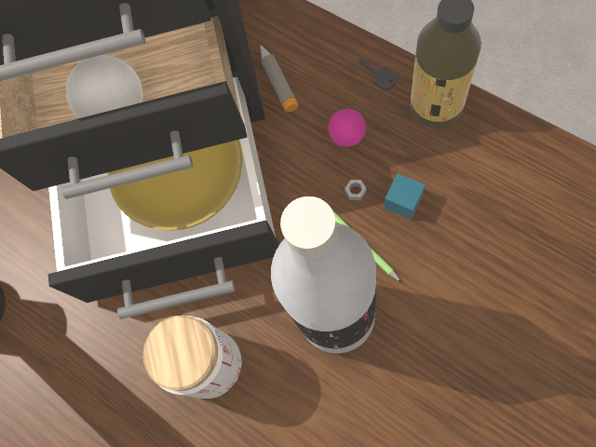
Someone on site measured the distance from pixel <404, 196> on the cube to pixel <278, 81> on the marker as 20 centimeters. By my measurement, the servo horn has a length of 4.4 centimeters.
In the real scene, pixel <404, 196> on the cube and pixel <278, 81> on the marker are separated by 20 centimeters, point to point.
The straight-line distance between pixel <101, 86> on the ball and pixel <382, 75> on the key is 32 centimeters.
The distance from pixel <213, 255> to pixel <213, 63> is 18 centimeters.
